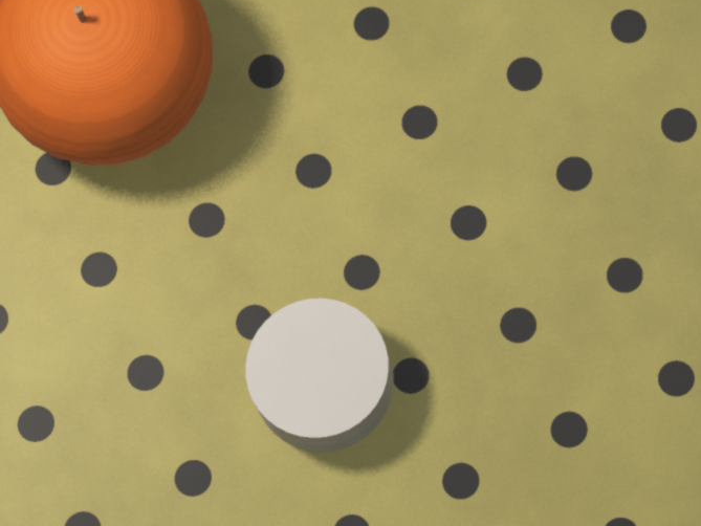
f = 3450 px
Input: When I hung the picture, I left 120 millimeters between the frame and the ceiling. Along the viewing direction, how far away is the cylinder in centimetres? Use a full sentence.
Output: The cylinder sits 115.7 centimeters from the camera.
